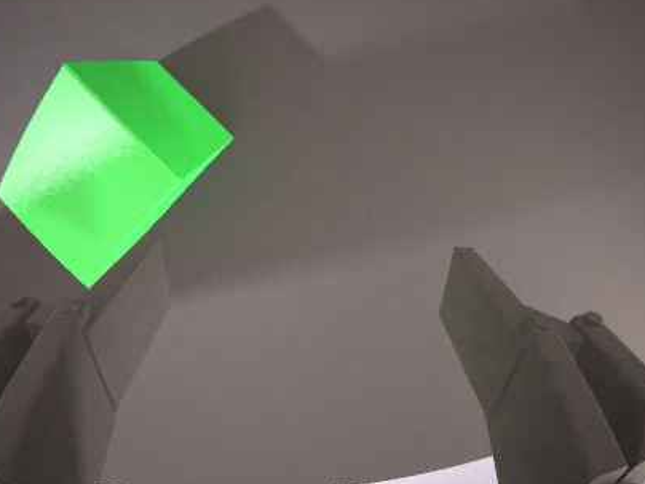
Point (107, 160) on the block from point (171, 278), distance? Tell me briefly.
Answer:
About 0.121 m apart.
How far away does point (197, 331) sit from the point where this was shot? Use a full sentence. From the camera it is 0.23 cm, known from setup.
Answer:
About 0.23 m, going by the photo. Is 0.23 cm a typo?
